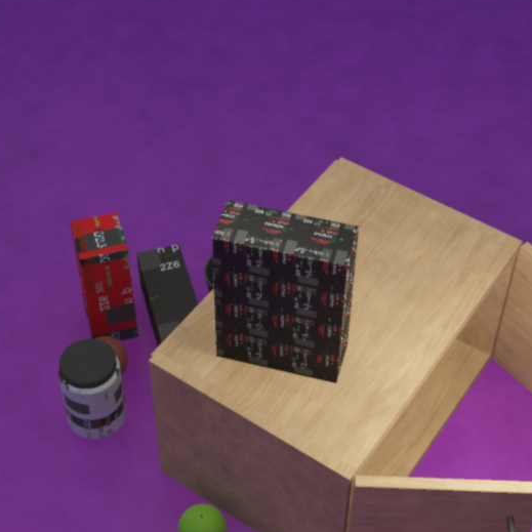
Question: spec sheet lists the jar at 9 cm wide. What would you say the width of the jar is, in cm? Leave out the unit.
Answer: 9

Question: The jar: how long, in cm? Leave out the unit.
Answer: 17

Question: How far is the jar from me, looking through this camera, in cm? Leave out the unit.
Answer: 171

